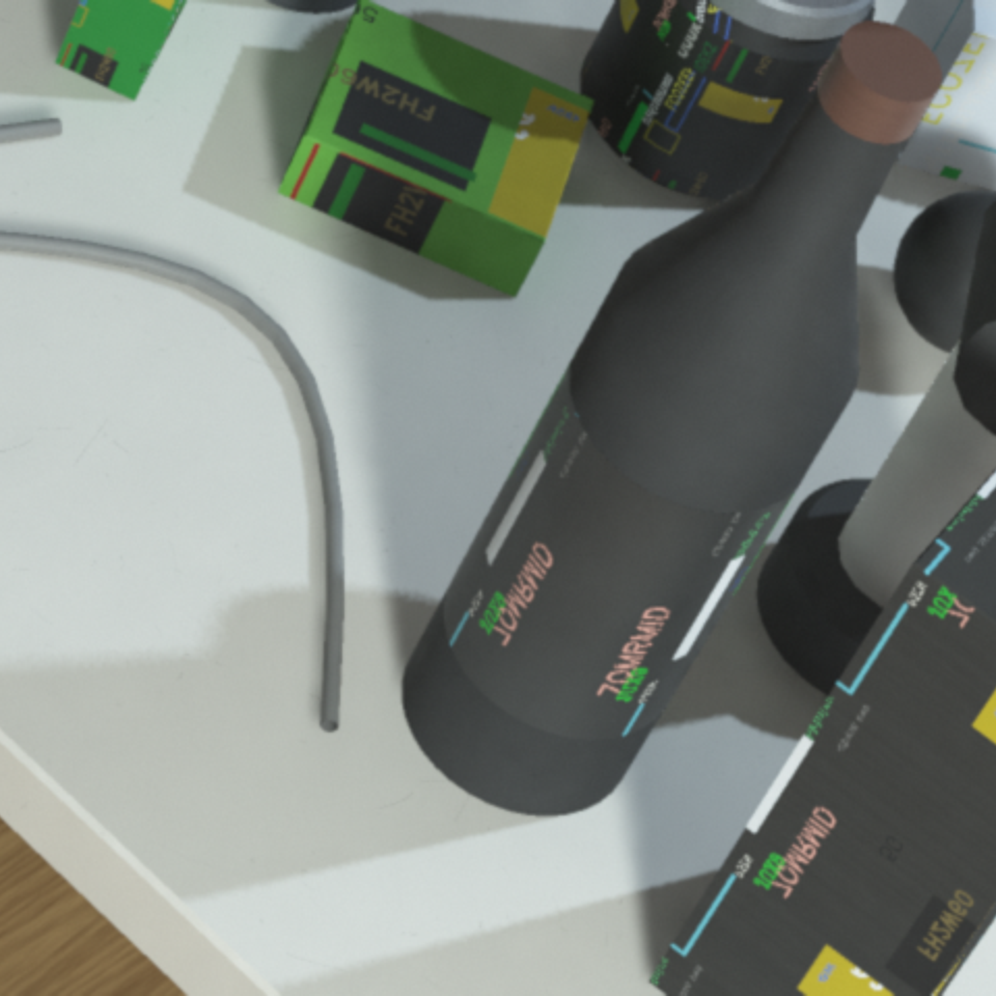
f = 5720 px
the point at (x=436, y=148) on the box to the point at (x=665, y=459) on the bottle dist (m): 0.28
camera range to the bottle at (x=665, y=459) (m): 1.63
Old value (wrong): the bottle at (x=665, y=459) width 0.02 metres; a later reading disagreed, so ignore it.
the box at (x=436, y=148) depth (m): 1.88
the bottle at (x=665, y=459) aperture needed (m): 0.07
